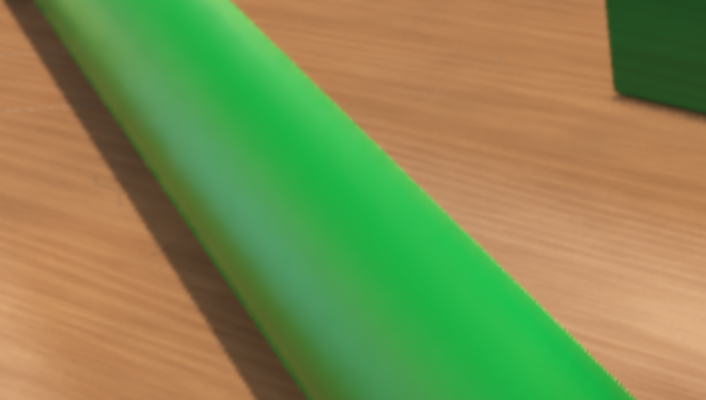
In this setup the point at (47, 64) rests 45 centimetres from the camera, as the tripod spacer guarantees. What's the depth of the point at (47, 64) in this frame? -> 45 centimetres
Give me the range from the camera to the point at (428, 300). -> about 25.1 centimetres
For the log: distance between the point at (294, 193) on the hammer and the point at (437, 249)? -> about 3.3 centimetres
